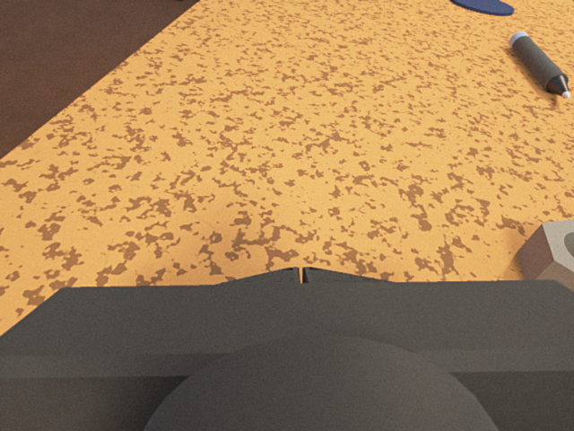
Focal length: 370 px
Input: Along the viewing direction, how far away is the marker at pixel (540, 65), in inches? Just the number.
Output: 13.1
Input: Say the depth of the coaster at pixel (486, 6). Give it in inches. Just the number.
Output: 19.7
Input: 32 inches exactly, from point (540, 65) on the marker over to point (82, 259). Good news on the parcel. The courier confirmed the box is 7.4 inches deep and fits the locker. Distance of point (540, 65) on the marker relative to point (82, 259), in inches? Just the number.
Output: 32
